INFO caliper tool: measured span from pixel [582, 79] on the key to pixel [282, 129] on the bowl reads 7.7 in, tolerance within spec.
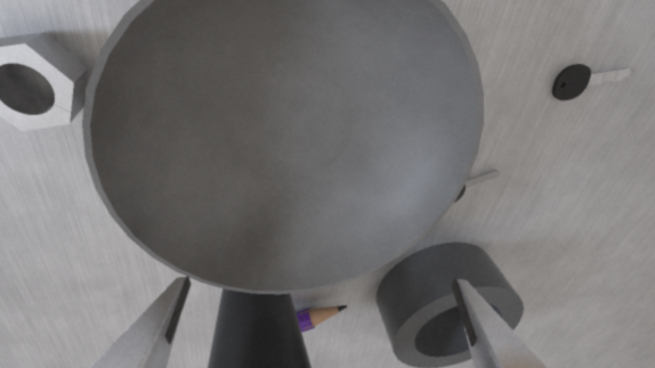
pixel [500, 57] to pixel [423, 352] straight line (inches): 9.7
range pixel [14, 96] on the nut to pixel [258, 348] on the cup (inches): 7.3
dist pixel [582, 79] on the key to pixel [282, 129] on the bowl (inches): 7.7
